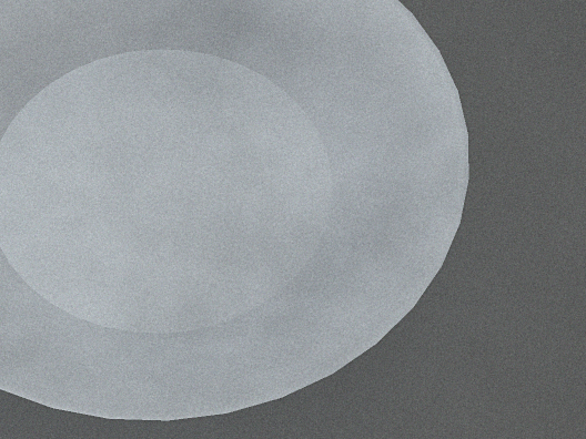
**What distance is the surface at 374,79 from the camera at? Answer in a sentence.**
I'd say 69.3 centimeters.

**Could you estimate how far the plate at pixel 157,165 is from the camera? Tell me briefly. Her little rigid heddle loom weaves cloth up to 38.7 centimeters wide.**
Roughly 68.7 centimeters.

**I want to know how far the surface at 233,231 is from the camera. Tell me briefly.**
Around 67.5 centimeters.

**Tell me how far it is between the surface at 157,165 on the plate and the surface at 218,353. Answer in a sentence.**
That's roughly 6.9 centimeters.

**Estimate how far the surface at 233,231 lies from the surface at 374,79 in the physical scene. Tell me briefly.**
Roughly 6.3 centimeters in a straight line.

